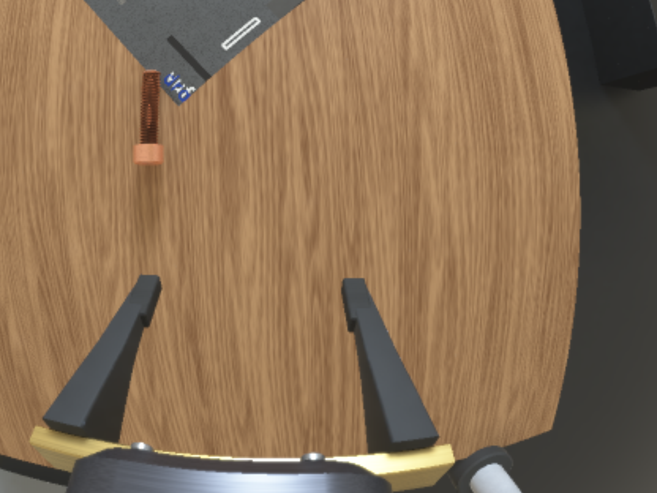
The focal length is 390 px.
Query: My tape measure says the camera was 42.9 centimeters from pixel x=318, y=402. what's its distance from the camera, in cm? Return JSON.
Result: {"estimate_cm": 42.9}
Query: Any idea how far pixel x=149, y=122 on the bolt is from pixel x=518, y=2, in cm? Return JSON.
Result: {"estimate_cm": 47.3}
